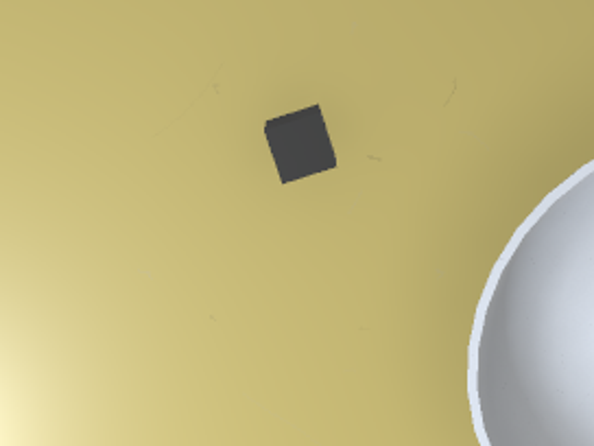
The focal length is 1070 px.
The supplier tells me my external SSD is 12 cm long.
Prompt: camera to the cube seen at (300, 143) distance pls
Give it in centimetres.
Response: 33.2 cm.

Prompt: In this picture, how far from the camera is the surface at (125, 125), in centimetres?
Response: 35 cm.

